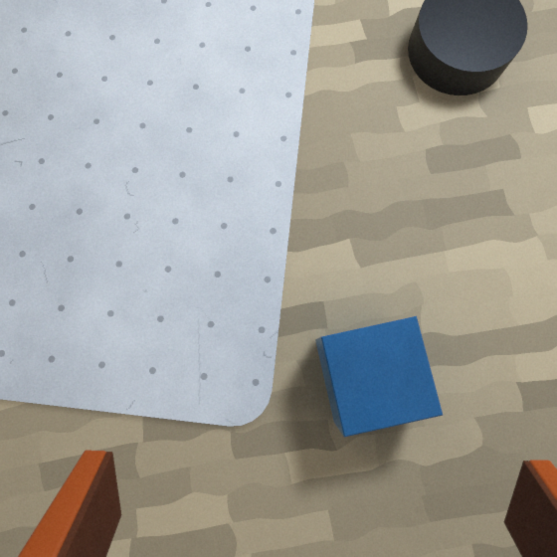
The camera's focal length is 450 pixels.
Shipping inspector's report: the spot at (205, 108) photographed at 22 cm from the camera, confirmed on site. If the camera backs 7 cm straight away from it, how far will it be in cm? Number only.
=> 29
